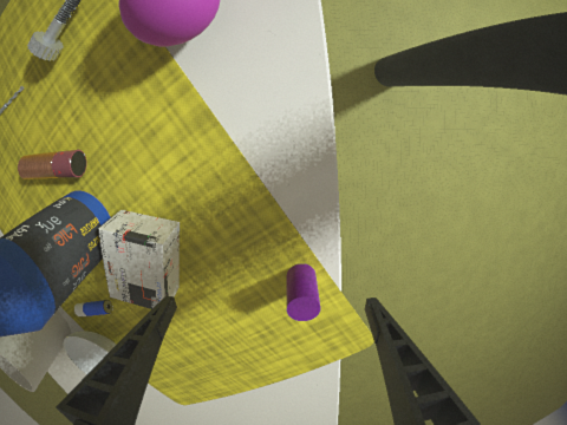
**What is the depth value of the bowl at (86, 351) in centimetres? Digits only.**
26.4

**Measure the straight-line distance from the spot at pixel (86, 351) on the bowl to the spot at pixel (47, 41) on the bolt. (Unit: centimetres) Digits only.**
33.7

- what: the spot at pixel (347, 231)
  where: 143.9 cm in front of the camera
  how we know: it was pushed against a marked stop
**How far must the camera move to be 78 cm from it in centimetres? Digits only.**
65.9

